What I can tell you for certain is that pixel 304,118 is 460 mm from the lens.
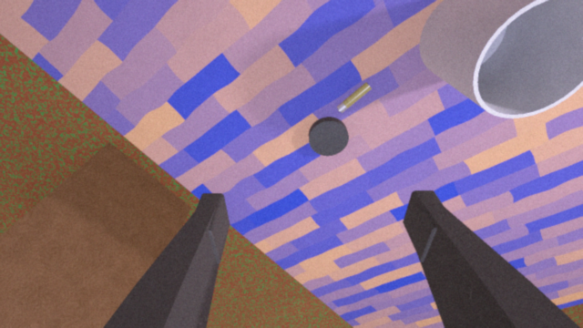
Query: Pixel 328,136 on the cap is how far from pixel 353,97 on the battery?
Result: 75 mm
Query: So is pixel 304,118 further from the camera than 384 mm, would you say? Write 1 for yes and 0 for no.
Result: 1
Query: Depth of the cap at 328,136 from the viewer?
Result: 458 mm
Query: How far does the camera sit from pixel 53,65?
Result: 420 mm
